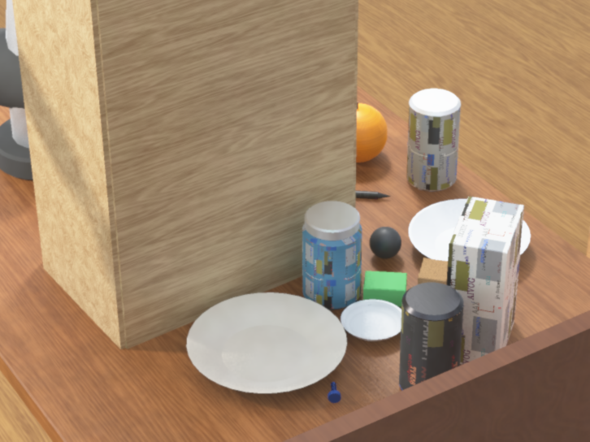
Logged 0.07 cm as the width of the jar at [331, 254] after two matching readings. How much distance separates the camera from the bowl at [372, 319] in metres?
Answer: Somewhere near 1.89 m.
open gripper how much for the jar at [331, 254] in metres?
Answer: 0.07 cm can't be right. It looks like about 0.07 m.
